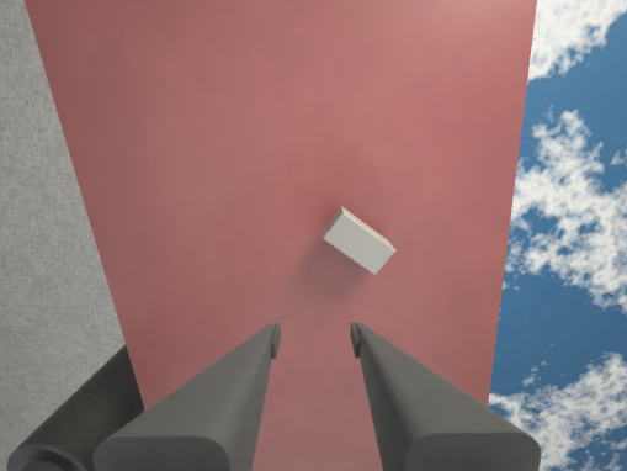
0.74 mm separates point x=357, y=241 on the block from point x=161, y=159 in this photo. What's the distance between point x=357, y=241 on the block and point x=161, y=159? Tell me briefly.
About 168 mm, going by the photo. Is 0.74 mm a typo?
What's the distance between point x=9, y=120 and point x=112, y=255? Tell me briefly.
It comes to 1185 mm.
